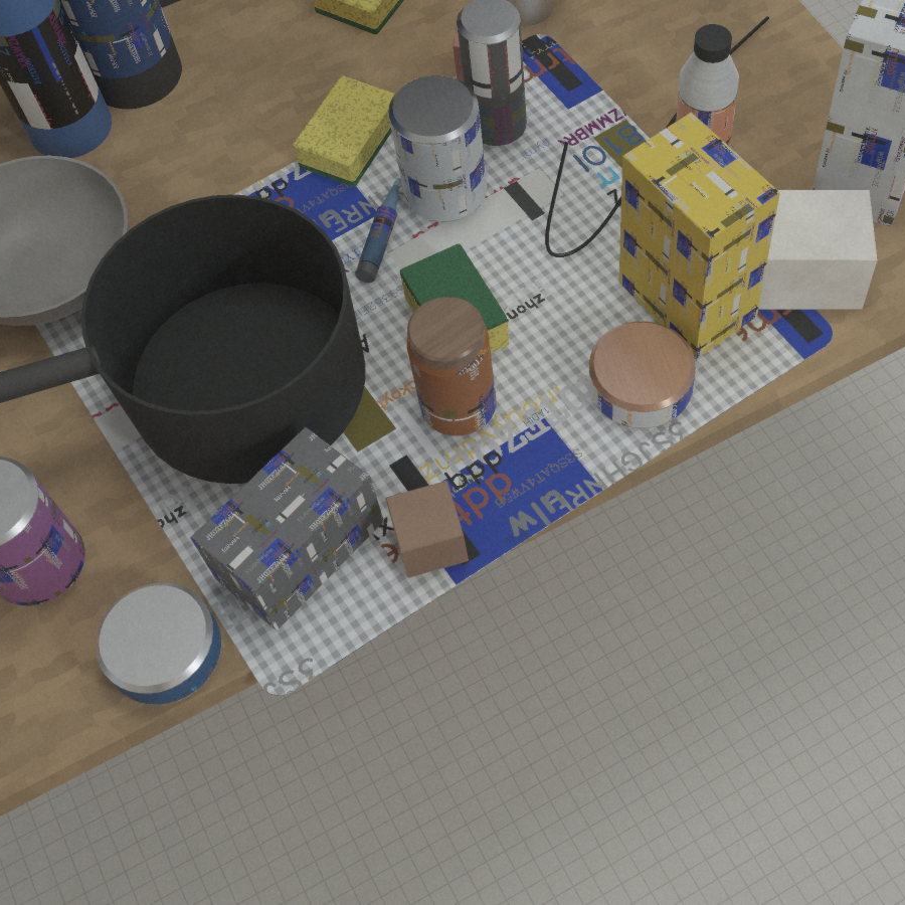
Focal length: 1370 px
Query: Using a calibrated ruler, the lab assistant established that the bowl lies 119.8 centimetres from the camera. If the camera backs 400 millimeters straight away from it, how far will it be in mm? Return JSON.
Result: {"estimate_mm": 1598}
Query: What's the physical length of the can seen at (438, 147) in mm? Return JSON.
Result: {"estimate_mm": 124}
